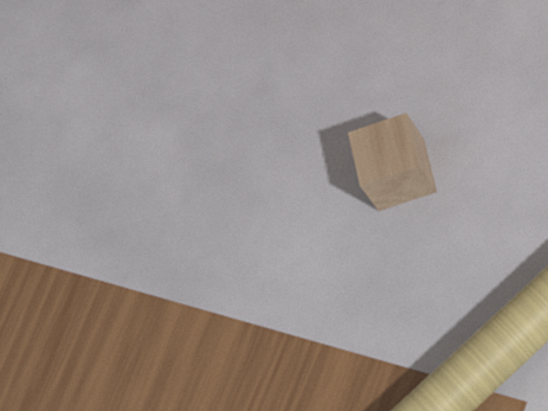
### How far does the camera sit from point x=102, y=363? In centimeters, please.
approximately 103.5cm

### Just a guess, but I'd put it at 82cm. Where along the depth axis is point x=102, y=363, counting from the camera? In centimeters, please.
approximately 103.5cm

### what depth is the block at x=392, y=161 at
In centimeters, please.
approximately 99.1cm

